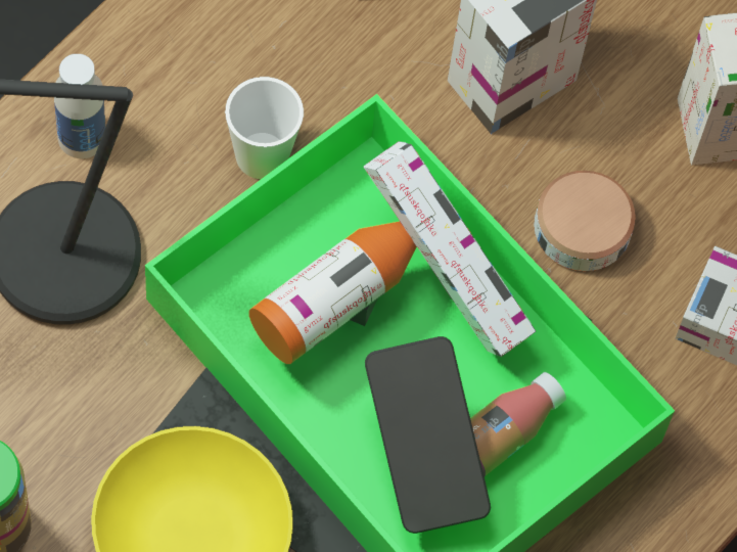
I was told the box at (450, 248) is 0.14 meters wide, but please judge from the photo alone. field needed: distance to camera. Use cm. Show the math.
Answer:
True size ≈ 4.4 cm
Opposite edges: (428, 263), (471, 234)
Apparent size = √((471 − 428)² + (263 − 234)²) = 52 px
Focal length ≈ 2980 px
Depth = focal length × true size / apparent size = 2980 × 4.4 / 52 = 252.2 cm
